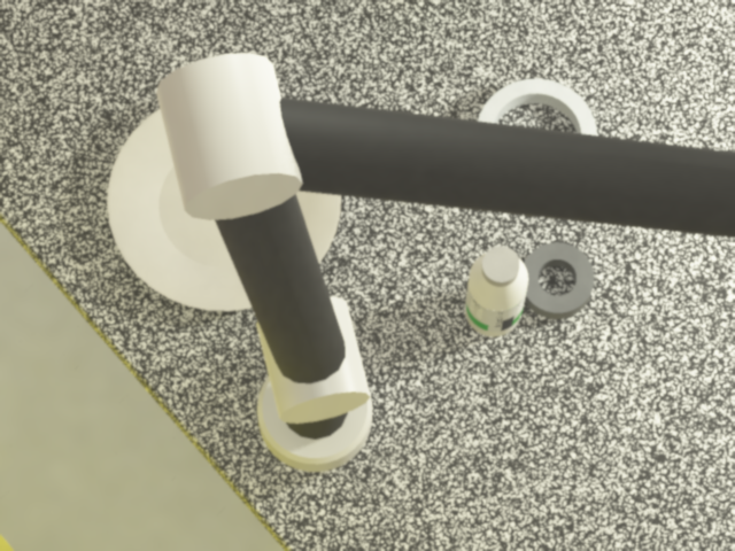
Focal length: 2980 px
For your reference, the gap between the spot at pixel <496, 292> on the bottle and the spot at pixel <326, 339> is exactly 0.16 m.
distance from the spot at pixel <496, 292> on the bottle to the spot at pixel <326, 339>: 0.16 m
